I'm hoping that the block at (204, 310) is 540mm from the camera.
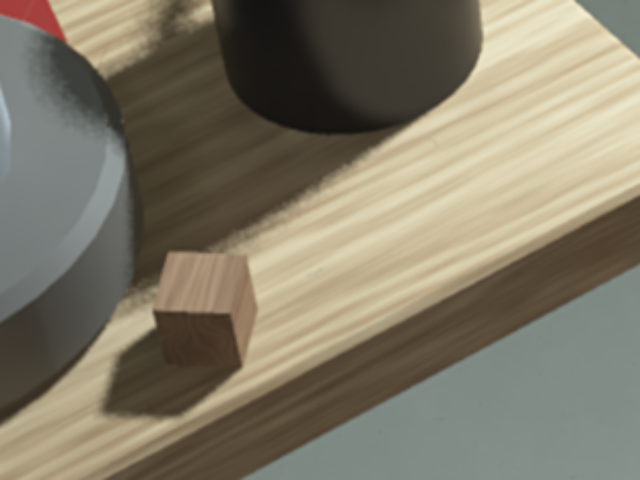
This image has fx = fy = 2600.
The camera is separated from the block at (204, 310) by 646mm.
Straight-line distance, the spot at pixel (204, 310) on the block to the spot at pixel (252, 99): 95mm.
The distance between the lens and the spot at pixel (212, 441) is 655mm.
